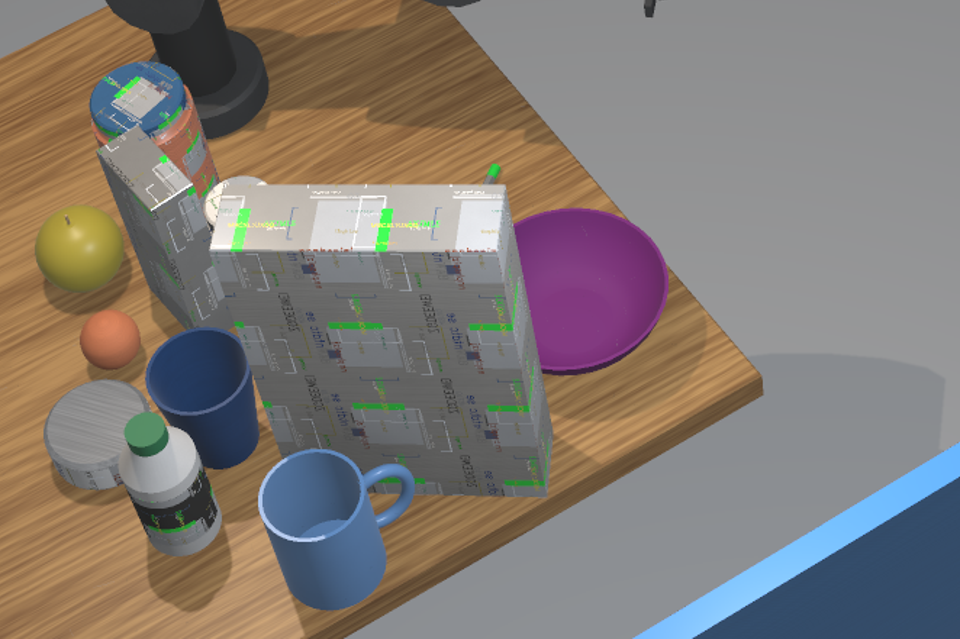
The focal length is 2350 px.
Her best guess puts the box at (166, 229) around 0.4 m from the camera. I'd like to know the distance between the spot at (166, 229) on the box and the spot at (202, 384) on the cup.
0.13 m

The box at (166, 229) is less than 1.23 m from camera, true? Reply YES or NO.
NO

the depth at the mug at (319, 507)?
1.75 m

